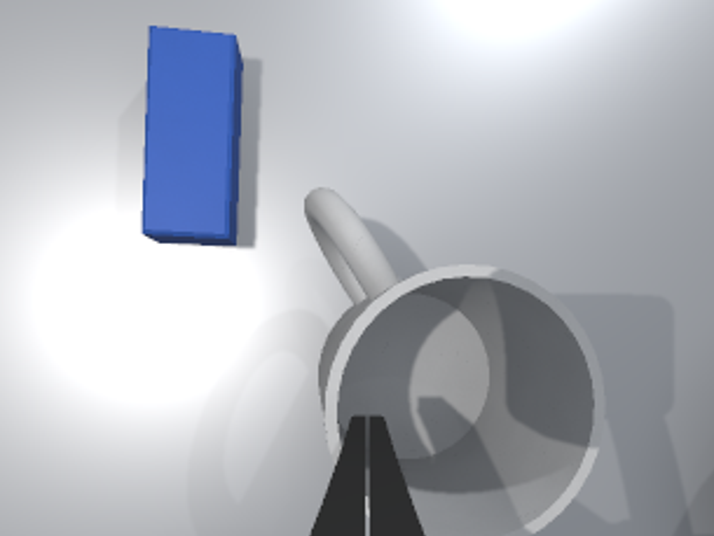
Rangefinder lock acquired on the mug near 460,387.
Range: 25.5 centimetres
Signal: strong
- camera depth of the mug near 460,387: 25.5 centimetres.
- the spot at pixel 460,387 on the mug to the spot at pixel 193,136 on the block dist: 16.8 centimetres.
